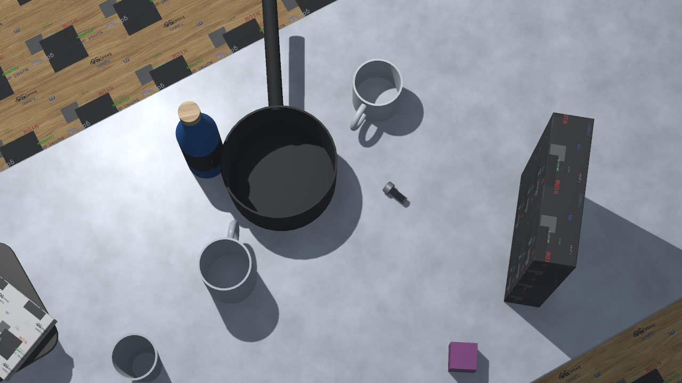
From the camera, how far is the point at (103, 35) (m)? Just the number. 2.62
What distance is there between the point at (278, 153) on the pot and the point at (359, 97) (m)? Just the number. 0.16
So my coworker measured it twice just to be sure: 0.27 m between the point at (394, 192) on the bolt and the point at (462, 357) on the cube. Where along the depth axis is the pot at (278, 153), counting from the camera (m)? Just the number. 1.9
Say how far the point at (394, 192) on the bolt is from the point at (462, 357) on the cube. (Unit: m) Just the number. 0.27
